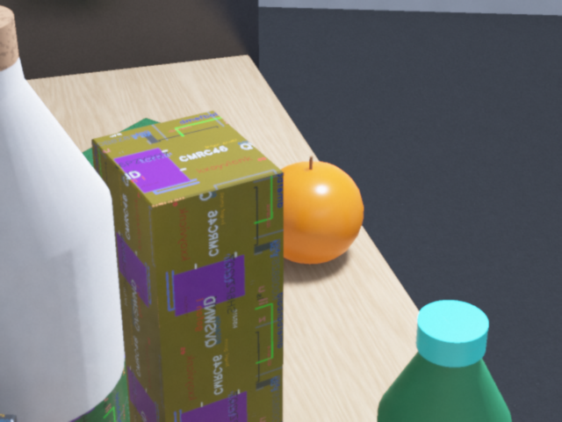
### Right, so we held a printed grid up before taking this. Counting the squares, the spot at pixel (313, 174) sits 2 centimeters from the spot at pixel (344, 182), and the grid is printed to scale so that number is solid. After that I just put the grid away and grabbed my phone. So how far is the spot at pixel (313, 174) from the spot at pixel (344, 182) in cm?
According to the information above, 2 centimeters.

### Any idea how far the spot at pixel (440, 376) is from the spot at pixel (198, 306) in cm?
I get 11 centimeters.

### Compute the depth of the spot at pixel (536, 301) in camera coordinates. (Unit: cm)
The camera is 212 centimeters from the spot at pixel (536, 301).

